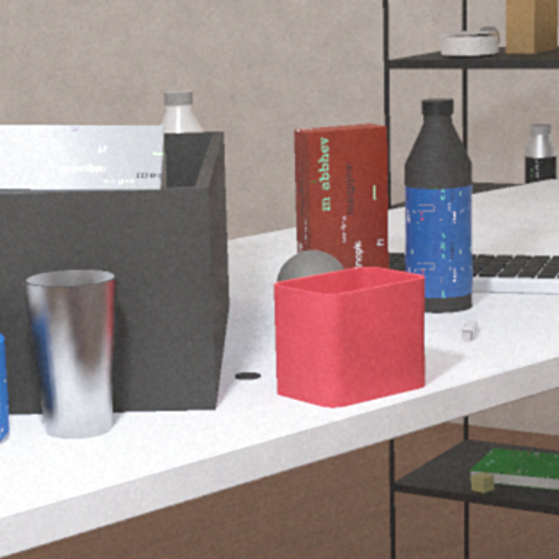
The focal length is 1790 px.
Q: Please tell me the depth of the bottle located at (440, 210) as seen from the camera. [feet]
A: 5.4
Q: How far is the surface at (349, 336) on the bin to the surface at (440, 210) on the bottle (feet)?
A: 1.1
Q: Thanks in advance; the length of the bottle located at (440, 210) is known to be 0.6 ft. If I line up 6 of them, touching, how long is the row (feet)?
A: 3.6
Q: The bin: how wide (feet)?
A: 0.3
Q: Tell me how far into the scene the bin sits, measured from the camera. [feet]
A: 4.1
